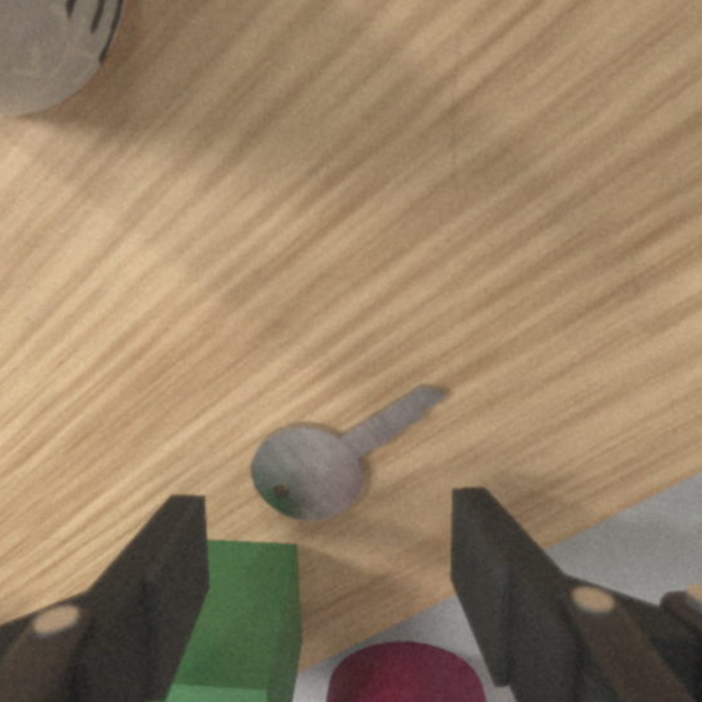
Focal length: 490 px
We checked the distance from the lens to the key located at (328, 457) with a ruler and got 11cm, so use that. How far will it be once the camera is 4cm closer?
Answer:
7cm
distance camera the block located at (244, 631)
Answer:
10.2cm
